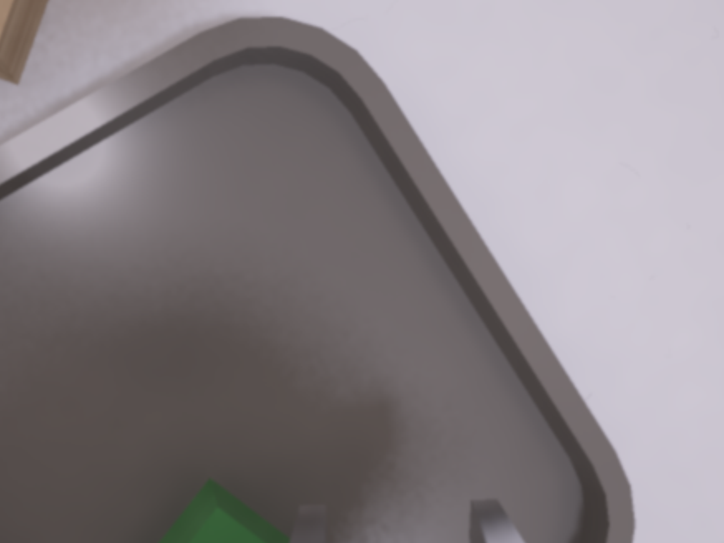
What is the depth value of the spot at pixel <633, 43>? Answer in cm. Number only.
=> 20.5
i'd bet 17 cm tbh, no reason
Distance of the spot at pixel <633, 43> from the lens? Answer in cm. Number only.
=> 20.5
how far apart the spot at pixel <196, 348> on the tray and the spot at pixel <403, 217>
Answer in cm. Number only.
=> 5.4
